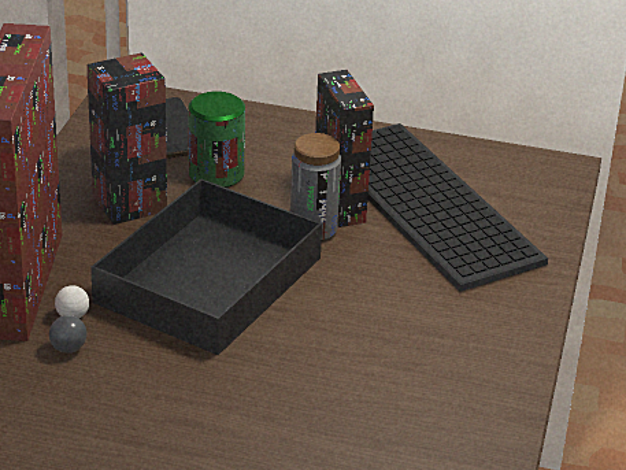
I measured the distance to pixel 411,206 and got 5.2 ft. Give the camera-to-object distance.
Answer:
No need to estimate: it's 5.2 ft.
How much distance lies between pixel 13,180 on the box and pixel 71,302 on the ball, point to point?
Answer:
I get 0.5 ft.
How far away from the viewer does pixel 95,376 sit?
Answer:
4.5 ft.
